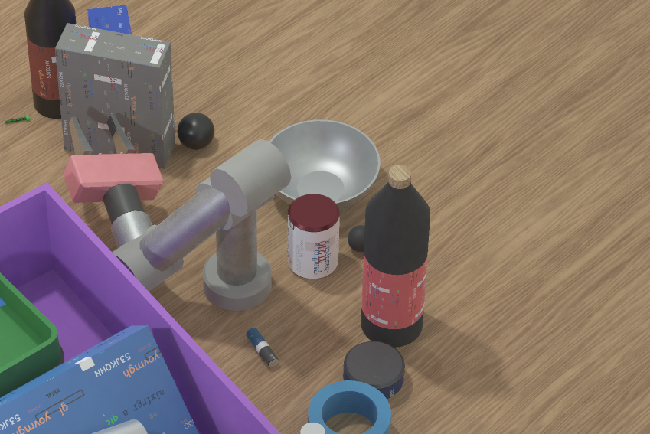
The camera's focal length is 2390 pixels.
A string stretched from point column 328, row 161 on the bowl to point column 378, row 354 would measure 0.4 meters.
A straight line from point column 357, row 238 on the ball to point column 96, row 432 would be 0.57 meters long.
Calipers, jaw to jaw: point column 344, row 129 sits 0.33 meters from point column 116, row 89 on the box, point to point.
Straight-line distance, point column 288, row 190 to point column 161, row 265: 0.29 meters.
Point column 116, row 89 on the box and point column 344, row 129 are 0.33 meters apart.
